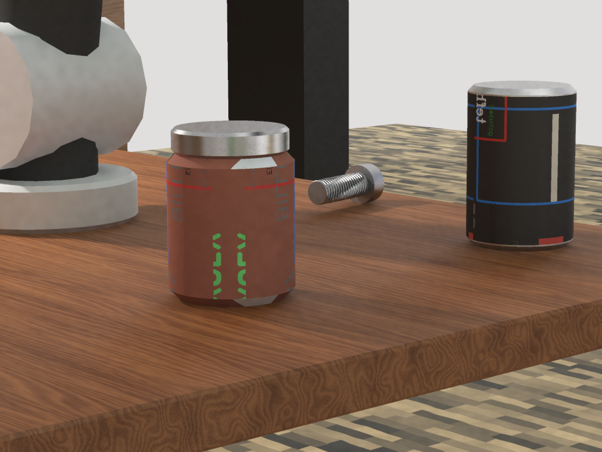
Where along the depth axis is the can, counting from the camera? 1.103 metres
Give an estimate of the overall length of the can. 0.118 metres
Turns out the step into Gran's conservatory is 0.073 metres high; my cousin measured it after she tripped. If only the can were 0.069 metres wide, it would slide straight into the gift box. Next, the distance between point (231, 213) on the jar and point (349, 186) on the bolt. 0.368 metres
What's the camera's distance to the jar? 0.937 metres
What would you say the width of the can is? 0.073 metres
